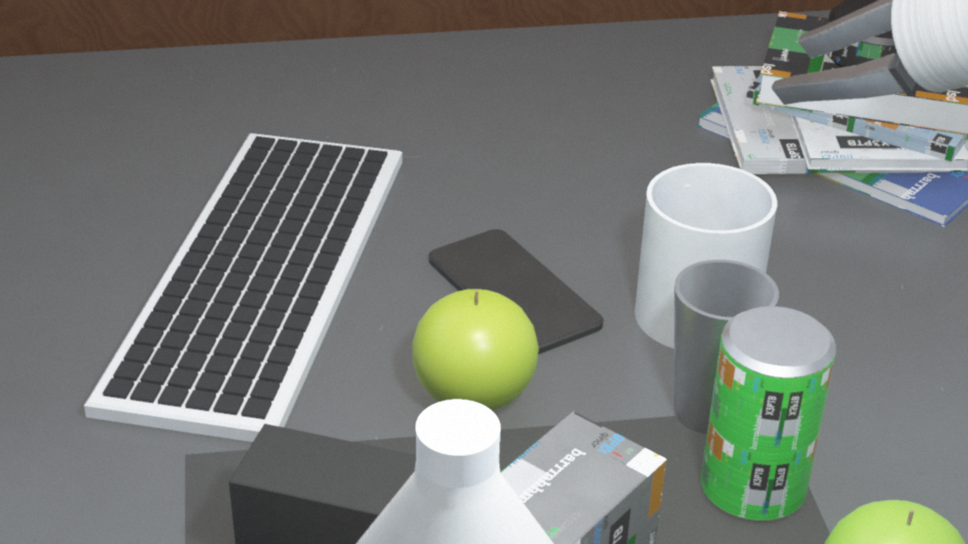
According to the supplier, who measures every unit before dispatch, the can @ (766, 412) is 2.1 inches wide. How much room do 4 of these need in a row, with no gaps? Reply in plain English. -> That would be 8.4 inches.
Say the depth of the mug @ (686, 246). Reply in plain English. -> Relative to the camera, the mug @ (686, 246) sits at a depth of 34.6 inches.
